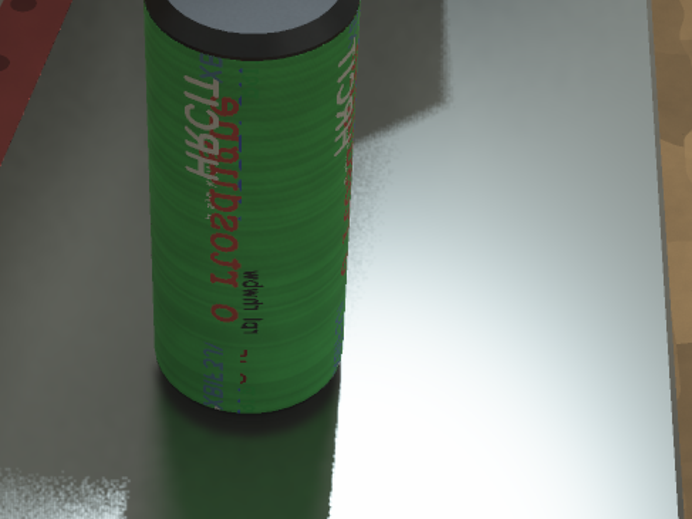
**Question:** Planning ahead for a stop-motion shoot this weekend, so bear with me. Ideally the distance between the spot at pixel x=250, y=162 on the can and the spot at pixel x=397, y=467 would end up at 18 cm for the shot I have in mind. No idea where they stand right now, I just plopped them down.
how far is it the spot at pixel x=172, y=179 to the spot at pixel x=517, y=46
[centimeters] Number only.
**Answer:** 20.9

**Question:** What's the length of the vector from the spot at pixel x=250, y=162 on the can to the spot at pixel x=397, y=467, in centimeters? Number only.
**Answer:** 10.6

